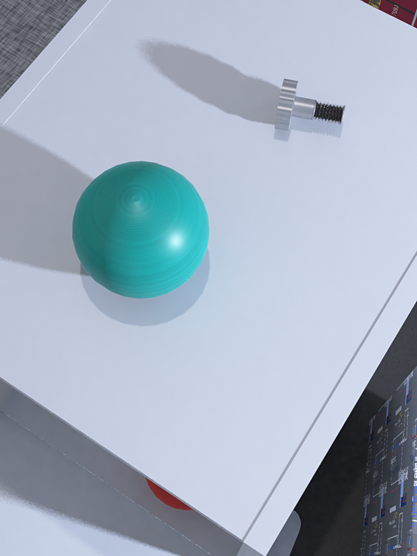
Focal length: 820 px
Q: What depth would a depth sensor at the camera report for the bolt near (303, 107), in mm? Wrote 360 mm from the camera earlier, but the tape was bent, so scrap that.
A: The camera sees the bolt near (303, 107) at a depth of 467 mm.
